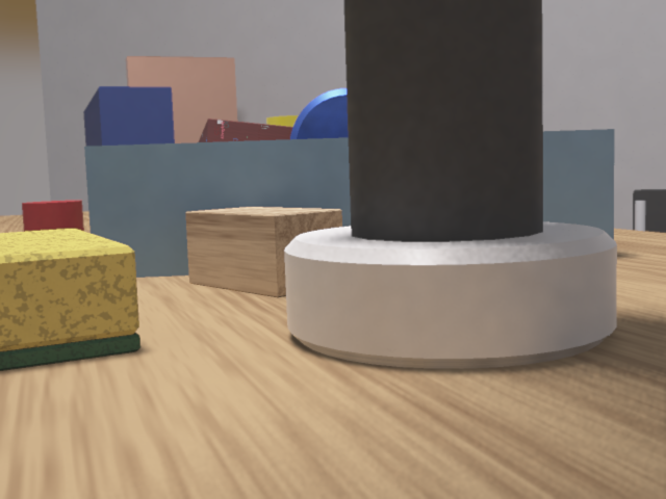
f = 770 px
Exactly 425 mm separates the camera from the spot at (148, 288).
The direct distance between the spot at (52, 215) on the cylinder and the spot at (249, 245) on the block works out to 366 mm.
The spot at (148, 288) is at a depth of 425 mm.
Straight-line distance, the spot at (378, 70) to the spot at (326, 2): 4162 mm.
